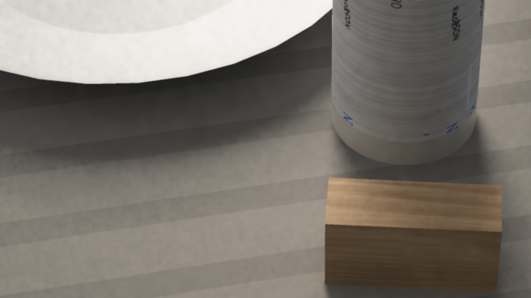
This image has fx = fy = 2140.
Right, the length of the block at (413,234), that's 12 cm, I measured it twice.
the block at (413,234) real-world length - 12 cm
